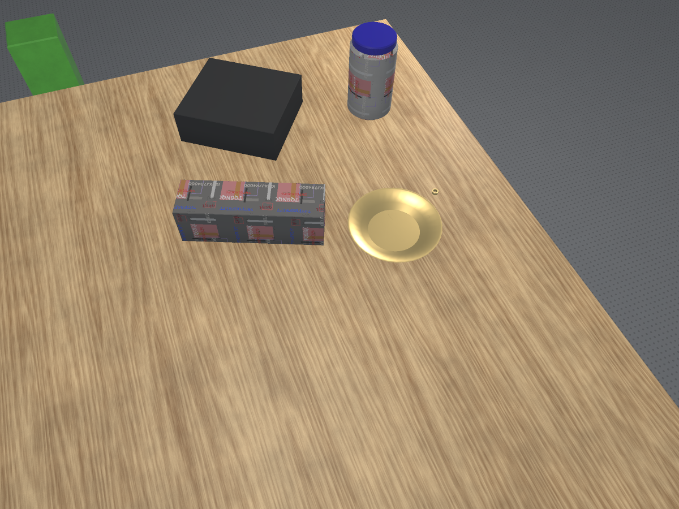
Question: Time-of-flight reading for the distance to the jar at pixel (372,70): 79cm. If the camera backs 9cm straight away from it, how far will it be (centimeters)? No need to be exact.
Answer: Going by the figure you gave, it's 88cm.

